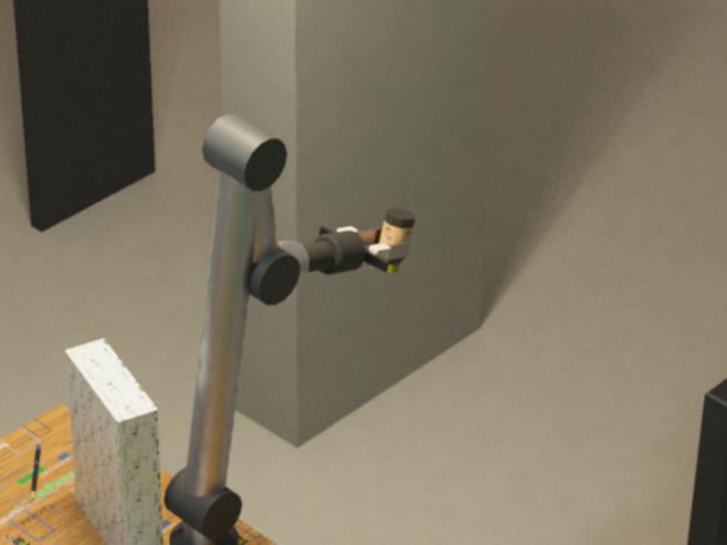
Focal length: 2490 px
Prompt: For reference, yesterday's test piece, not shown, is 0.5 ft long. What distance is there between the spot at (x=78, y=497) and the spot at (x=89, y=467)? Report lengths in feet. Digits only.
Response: 0.4

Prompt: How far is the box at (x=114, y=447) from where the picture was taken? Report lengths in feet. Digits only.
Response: 11.5

